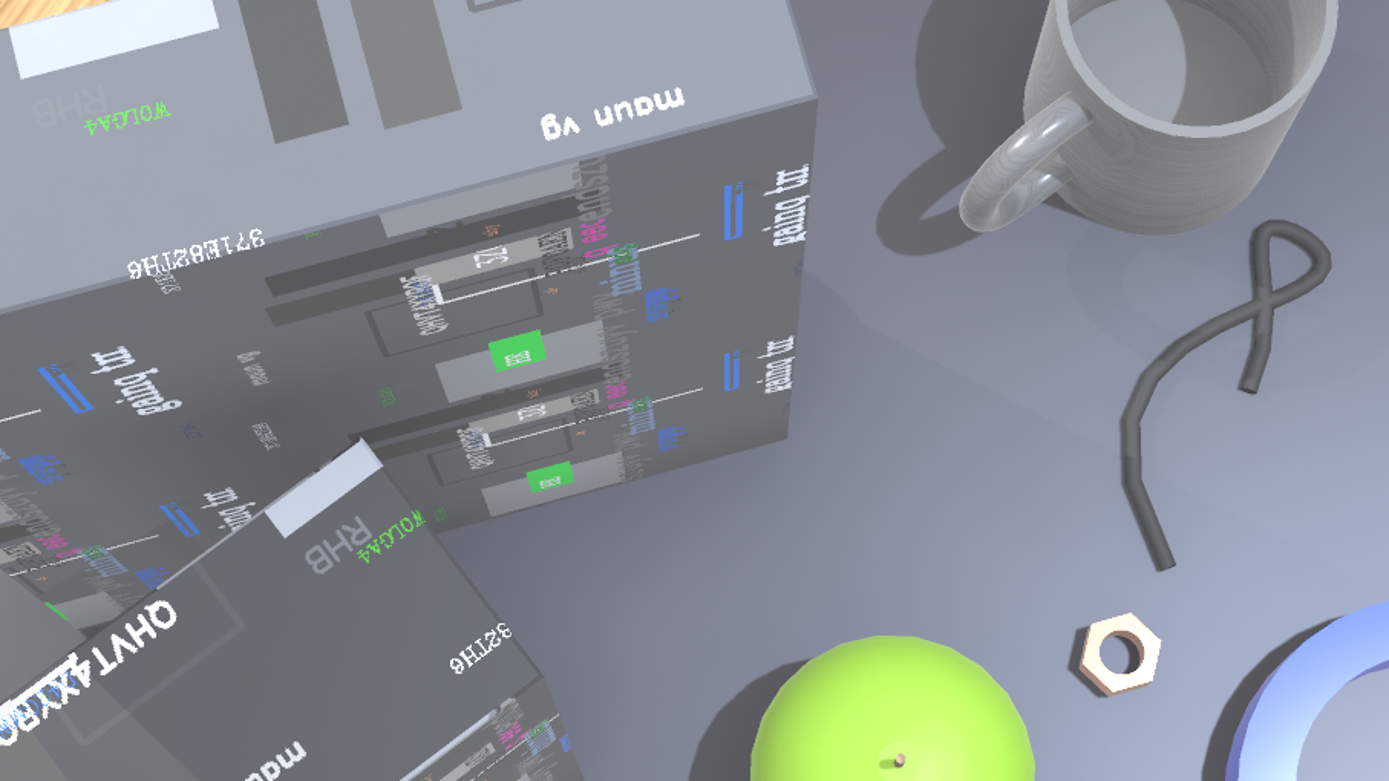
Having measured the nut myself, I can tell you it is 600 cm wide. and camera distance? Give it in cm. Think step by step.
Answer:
600 cm can't be right, so I'll go by the picture.
Actual size ≈ 2.2 cm
Opposite edges: (1089, 627), (1149, 682)
Size in pixels = √((1149 − 1089)² + (682 − 627)²) = 81 px
Focal length ≈ 3220 px
Depth = focal length × actual size / size in pixels = 3220 × 2.2 / 81 = 87.5 cm
